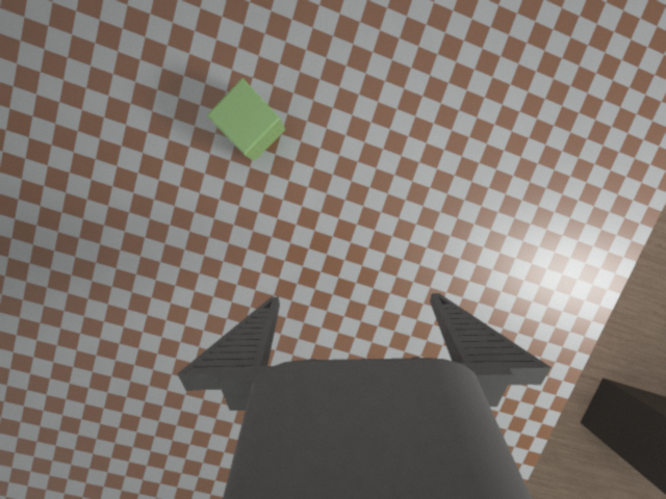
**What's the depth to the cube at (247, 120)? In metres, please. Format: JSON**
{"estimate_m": 0.159}

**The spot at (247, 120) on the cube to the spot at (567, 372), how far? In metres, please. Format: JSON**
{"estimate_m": 0.295}

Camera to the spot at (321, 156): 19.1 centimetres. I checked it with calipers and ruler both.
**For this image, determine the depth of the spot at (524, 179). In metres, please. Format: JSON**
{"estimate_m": 0.202}

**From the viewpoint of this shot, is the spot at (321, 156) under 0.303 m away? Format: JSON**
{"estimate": true}

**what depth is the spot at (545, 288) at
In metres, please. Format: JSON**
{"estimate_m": 0.216}

